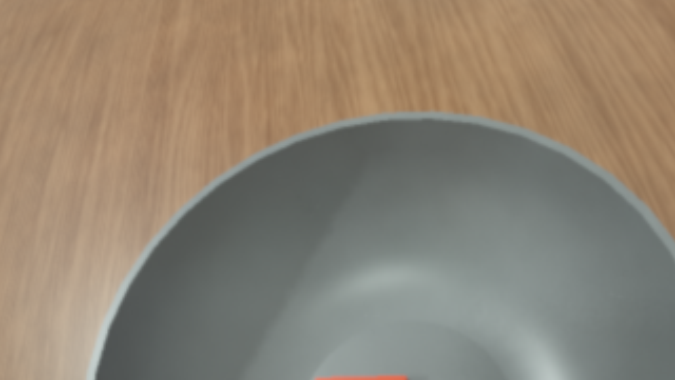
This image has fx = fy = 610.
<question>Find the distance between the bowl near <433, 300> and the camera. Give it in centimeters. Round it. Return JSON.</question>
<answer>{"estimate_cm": 19}</answer>
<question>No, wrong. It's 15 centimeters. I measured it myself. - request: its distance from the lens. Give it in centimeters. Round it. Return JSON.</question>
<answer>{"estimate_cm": 15}</answer>
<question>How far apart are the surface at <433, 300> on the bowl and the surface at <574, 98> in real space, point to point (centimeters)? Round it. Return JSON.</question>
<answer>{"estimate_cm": 9}</answer>
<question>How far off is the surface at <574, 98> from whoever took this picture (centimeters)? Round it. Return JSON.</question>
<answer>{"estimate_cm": 18}</answer>
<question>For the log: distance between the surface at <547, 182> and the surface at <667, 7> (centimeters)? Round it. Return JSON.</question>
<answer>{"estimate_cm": 12}</answer>
